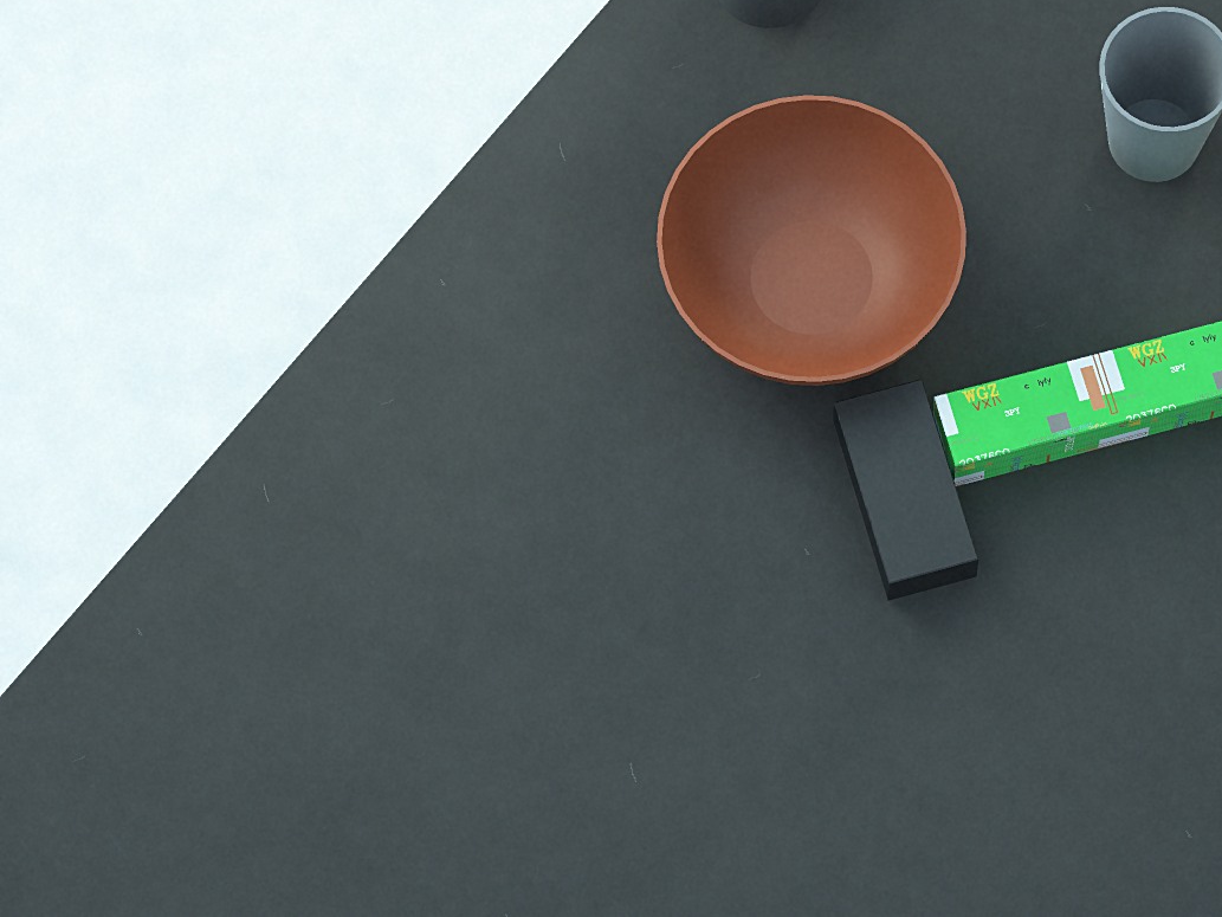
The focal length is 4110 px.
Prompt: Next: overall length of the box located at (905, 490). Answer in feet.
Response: 0.4 feet.

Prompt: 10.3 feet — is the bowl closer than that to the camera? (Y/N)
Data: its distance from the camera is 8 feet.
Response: Y.

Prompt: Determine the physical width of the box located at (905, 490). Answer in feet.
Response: 0.2 feet.

